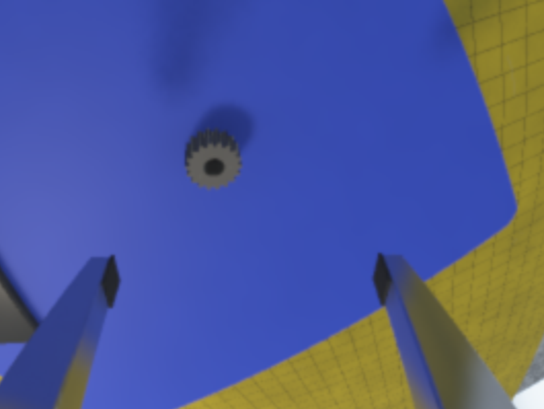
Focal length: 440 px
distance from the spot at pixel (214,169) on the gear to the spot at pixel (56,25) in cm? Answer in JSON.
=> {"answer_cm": 9}
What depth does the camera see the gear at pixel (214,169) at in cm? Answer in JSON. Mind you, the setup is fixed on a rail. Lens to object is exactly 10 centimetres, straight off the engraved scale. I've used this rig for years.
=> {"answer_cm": 10}
